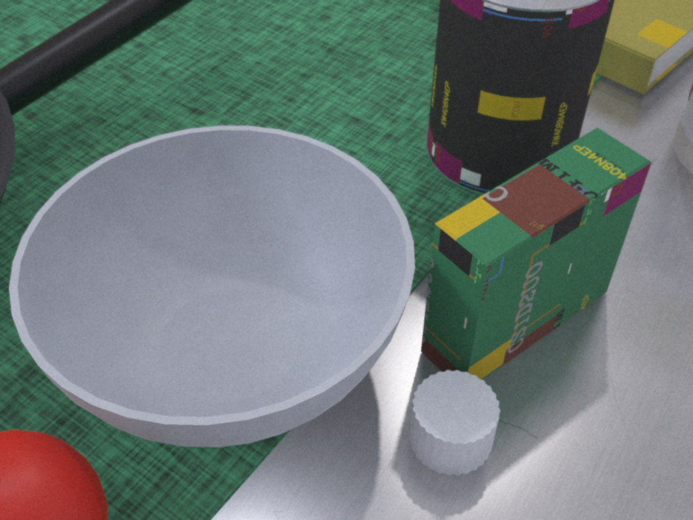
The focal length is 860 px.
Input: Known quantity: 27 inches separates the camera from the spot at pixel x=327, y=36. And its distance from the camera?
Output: 27 inches
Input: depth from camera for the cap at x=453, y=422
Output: 16.3 inches
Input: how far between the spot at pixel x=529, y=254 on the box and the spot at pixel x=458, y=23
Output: 6 inches
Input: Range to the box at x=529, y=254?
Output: 16.1 inches
